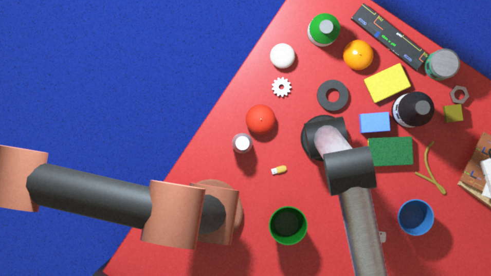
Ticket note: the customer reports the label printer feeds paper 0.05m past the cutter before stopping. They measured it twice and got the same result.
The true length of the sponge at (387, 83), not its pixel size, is 0.09m.
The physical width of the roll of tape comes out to 0.07m.
